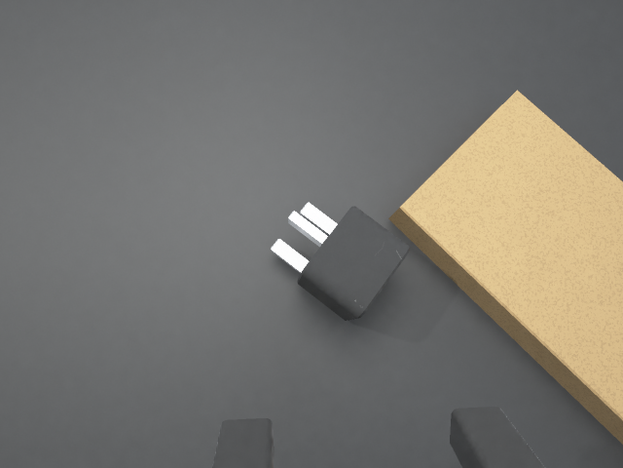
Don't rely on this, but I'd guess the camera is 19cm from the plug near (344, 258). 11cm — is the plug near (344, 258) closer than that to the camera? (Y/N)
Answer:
N
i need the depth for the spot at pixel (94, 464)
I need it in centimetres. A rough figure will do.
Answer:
19cm
